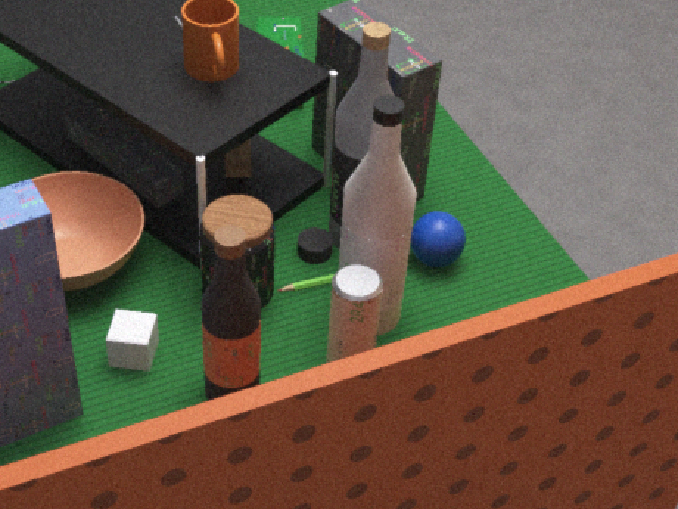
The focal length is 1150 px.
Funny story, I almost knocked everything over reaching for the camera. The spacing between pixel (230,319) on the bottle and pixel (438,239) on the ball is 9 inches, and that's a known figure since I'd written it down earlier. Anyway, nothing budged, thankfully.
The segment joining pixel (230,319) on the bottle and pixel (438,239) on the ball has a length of 9 inches.
